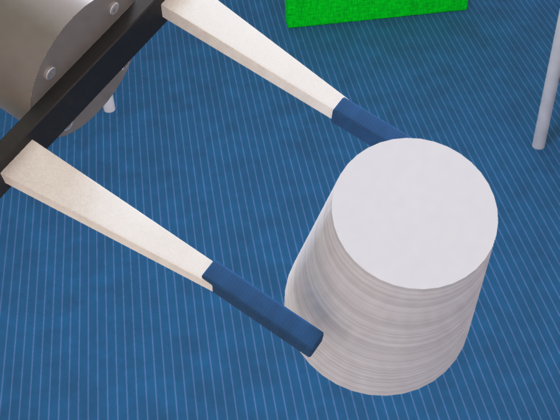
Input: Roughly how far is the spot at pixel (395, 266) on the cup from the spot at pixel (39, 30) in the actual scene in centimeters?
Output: The direct distance between the spot at pixel (395, 266) on the cup and the spot at pixel (39, 30) works out to 14.4 cm.
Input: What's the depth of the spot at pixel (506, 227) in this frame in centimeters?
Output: The camera is separated from the spot at pixel (506, 227) by 188.3 cm.
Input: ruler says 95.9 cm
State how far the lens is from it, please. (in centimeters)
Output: The depth of the spot at pixel (506, 227) is 95.9 cm.
